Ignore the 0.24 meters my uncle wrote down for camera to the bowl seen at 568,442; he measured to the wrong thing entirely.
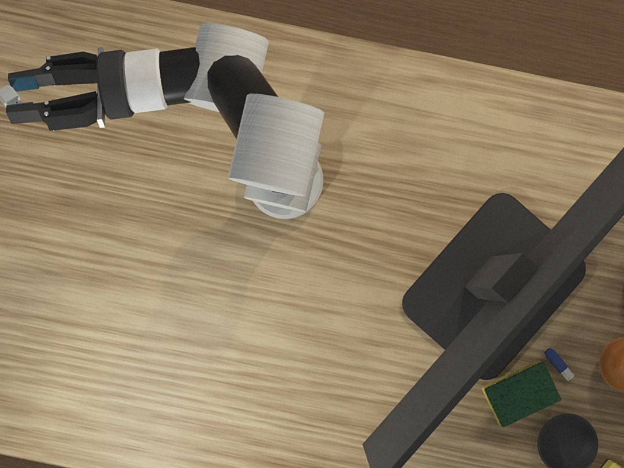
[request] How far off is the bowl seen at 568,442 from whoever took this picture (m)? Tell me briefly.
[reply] Somewhere near 1.81 meters.
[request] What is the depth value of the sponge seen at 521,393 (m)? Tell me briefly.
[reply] I'd estimate 1.78 meters.
